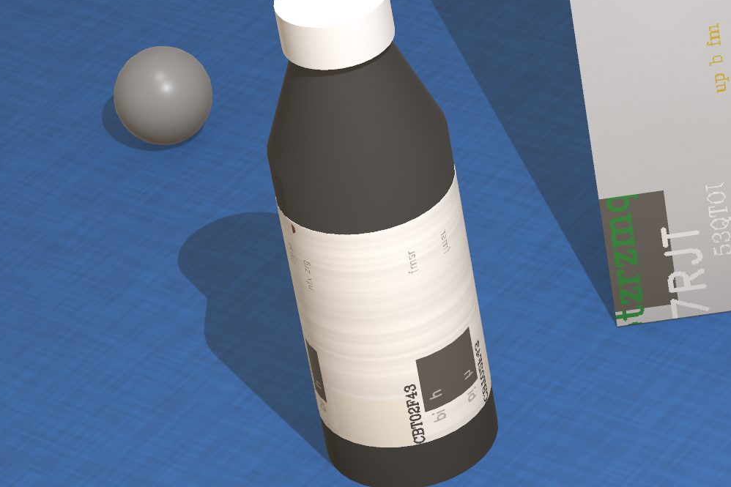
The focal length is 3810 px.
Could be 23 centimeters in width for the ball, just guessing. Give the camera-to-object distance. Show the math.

True size ≈ 3.1 cm
Endpoints: (128, 129), (197, 61)
Size in the image = √((197 - 128)² + (129 - 61)²) = 97 px
Depth = focal length × true size / size in the image = 3810 × 3.1 / 97 = 121.8 cm
